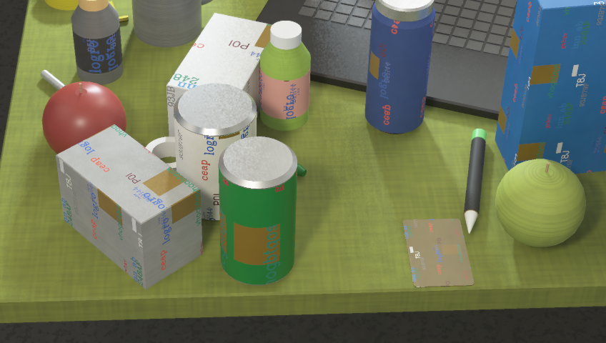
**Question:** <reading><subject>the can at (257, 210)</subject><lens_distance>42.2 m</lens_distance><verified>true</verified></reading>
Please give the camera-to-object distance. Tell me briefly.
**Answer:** That 42.2 m doesn't fit this picture. I'd estimate 42.2 inches.

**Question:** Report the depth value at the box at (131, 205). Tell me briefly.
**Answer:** The box at (131, 205) sits about 43 inches away.

